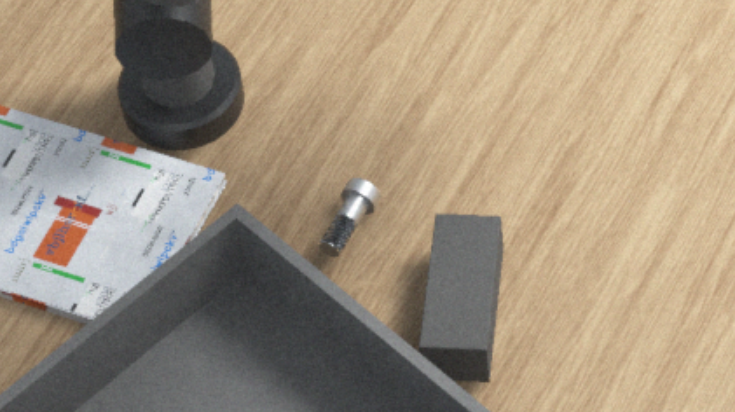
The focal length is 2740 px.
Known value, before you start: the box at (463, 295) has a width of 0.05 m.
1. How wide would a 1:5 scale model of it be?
0.01 m
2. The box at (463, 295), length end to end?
0.12 m
